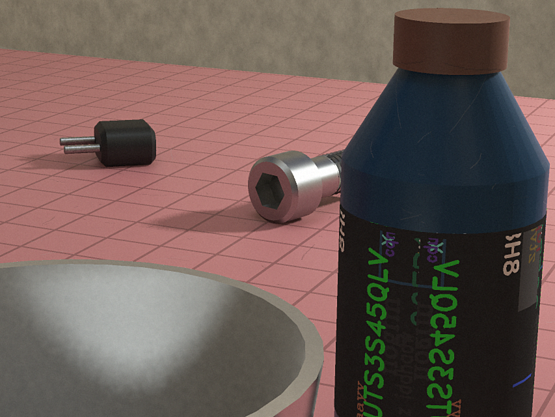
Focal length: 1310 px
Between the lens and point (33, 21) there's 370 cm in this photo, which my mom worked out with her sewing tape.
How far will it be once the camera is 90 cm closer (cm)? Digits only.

280

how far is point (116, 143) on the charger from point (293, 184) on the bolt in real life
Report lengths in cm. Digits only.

10.8

